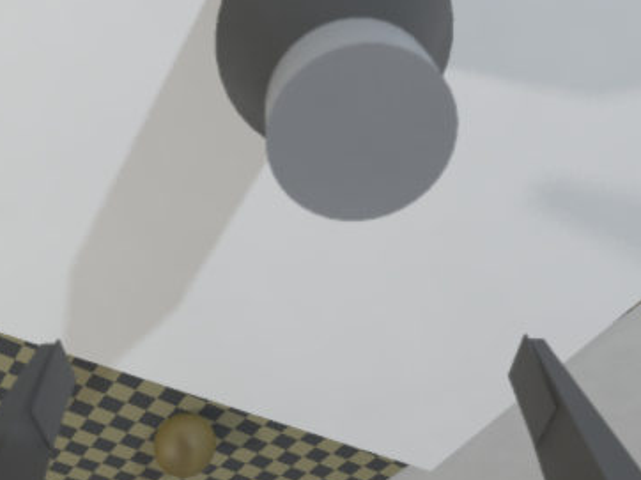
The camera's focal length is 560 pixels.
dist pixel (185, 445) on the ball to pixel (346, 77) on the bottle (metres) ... 0.303
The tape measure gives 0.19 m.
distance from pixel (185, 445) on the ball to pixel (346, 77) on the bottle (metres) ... 0.19
